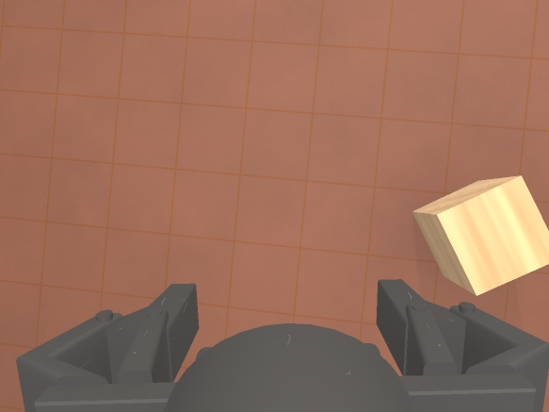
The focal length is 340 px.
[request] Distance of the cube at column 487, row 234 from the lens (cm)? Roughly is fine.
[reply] About 13 cm from the camera.
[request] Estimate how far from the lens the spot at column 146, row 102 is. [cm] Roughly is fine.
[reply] Roughly 18 cm from the viewpoint.
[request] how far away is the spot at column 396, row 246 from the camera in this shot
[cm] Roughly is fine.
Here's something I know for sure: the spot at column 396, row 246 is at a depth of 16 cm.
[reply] That's 16 cm.
